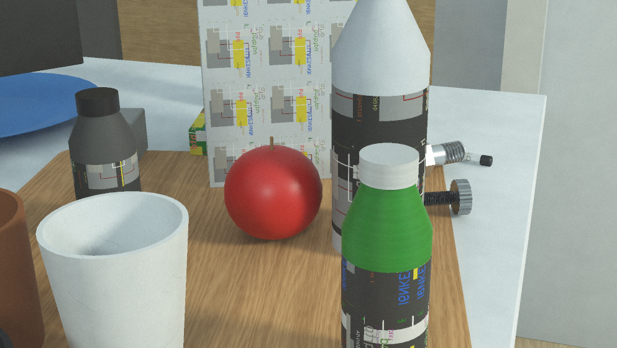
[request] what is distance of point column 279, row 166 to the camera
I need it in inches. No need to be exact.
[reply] 22 inches
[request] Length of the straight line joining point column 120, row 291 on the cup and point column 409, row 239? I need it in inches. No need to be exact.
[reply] 6 inches
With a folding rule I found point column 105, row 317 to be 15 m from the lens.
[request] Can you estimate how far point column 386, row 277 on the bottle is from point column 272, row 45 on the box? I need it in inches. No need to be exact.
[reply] 12 inches
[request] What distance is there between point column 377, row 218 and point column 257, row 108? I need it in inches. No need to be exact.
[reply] 12 inches
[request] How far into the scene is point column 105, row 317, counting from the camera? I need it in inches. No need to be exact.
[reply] 15 m can't be right. It looks like about 15 inches.
